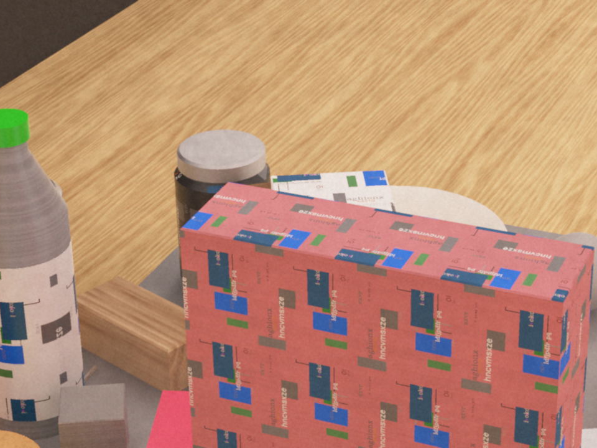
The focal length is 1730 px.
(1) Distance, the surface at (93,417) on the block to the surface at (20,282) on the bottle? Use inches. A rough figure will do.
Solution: Approx. 4 inches.
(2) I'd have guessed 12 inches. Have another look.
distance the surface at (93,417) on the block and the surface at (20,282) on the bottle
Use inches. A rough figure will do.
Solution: Approx. 4 inches.
